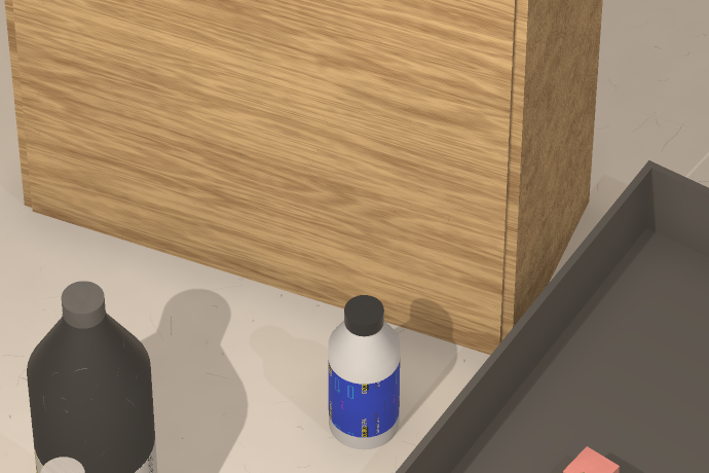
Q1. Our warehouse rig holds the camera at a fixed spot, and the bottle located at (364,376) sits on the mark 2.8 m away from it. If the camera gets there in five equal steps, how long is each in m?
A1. That would be 0.56 metres.

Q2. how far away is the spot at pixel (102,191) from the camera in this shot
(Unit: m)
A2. Depth: 2.97 metres.

